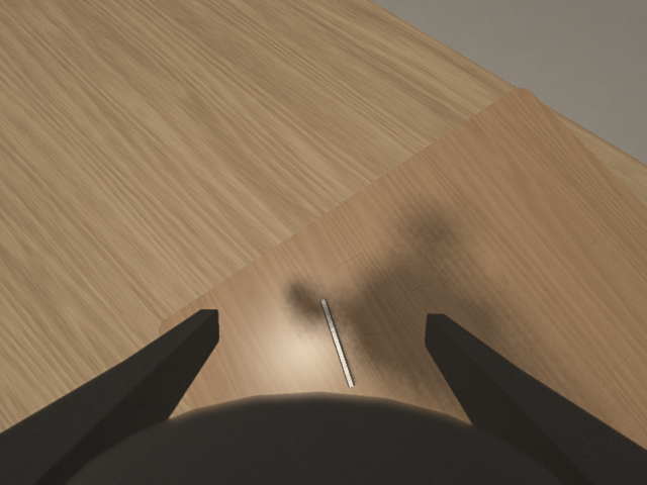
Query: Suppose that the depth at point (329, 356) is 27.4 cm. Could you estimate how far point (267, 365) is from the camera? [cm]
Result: 27.8
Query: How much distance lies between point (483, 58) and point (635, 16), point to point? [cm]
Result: 64.5
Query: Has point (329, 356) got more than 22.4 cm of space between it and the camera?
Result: yes
